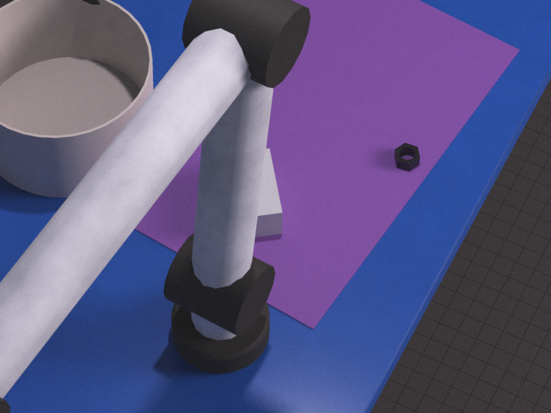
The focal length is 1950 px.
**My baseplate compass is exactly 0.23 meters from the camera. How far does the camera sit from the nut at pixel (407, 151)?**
2.15 meters

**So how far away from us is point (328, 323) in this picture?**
2.03 meters

